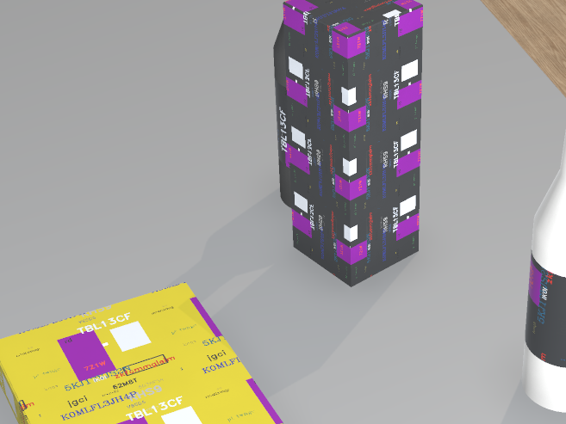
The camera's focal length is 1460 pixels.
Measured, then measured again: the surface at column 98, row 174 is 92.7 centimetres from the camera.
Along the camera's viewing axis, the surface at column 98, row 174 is 92.7 centimetres out.
